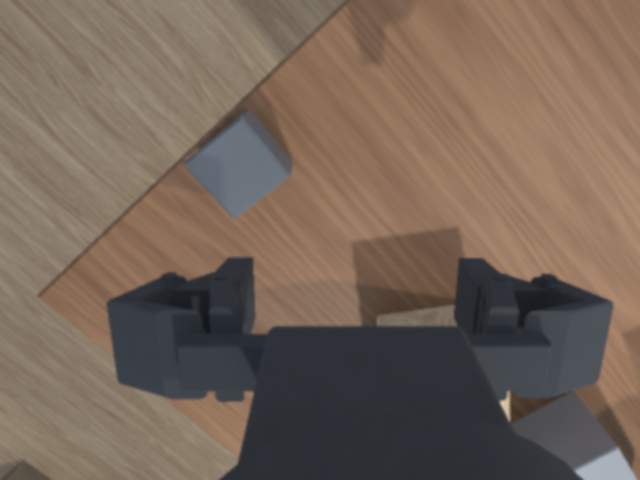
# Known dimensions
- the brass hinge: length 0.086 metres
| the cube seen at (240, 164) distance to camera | 0.219 metres |
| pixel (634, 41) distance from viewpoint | 0.234 metres |
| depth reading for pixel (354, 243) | 0.268 metres |
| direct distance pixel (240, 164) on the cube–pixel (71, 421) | 1.481 metres |
